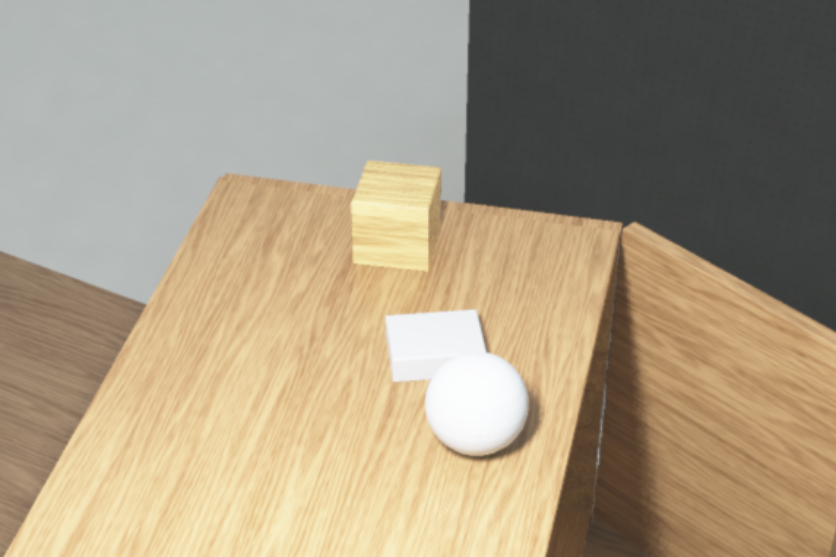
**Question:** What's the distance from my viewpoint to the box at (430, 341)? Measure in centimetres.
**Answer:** 112.2

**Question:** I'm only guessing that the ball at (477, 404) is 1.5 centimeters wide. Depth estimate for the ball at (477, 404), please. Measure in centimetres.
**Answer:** 102.1

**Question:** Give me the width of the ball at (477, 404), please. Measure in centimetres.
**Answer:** 6.5

